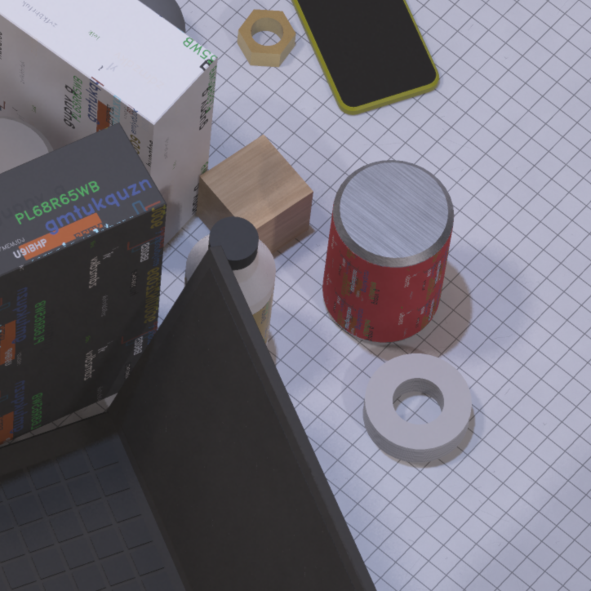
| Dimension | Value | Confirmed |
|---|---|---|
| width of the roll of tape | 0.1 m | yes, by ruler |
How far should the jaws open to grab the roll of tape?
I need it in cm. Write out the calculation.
True size = 10.0 cm, as given
No estimate is needed, so the answer is 10.0 cm.
